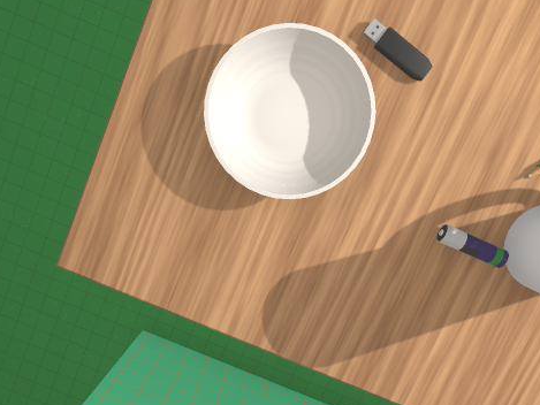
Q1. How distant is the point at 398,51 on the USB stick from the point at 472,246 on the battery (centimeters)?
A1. 15 centimetres

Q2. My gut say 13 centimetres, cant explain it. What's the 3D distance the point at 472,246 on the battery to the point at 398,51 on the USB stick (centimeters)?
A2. 15 centimetres

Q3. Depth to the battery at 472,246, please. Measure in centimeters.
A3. 31 centimetres

